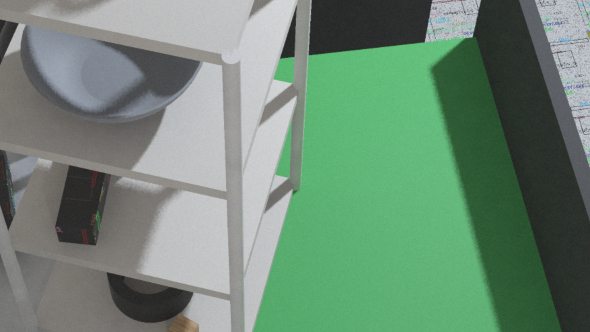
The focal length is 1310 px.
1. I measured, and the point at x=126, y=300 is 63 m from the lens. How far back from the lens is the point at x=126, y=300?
That 63 m doesn't fit this picture. I'd estimate 63.3 inches.
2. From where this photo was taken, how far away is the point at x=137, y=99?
51.1 inches
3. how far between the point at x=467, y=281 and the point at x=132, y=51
23.7 inches
